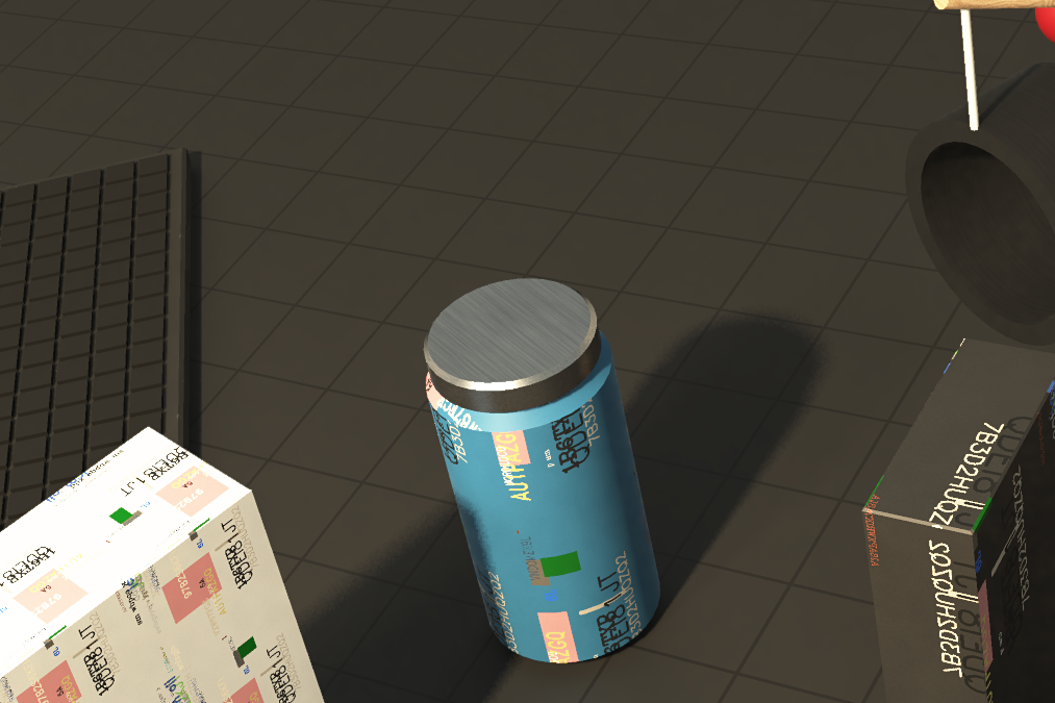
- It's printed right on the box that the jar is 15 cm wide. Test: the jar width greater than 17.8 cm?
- no
